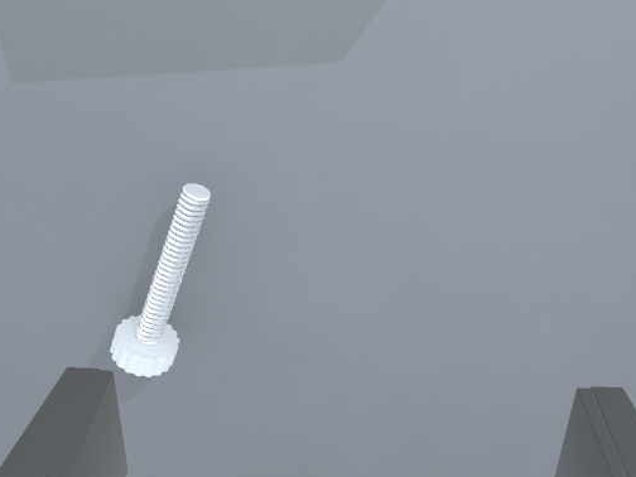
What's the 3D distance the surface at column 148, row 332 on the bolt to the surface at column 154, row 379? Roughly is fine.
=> 1 in
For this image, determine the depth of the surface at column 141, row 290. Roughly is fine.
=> 7 in
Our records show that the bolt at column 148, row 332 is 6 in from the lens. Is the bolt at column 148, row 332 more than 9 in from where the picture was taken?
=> No
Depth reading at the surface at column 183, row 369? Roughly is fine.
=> 7 in
